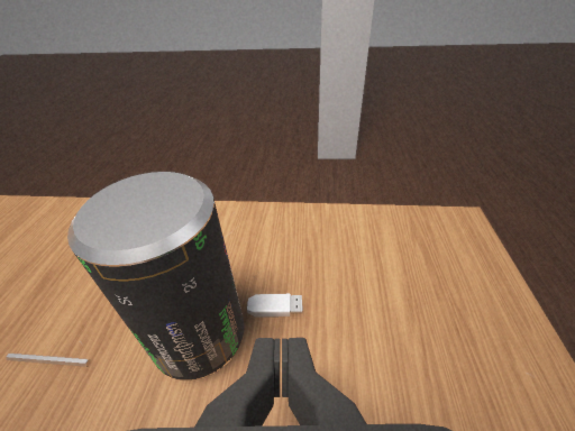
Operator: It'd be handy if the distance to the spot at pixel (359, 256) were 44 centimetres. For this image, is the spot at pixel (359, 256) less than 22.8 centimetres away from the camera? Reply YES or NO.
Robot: NO.
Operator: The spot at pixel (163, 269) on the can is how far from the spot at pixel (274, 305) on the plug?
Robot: 11.8 centimetres.
